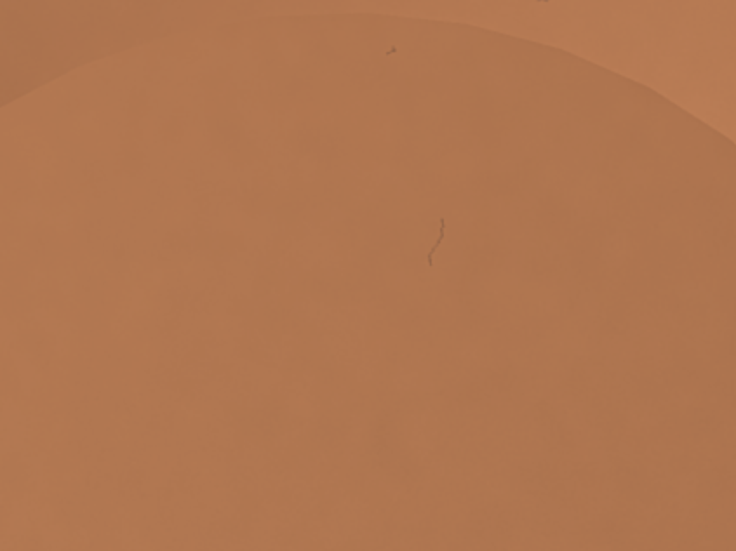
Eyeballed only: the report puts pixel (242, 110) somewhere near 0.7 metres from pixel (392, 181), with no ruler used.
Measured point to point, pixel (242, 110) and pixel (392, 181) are 0.02 metres apart.
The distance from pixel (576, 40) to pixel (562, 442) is 0.06 metres.
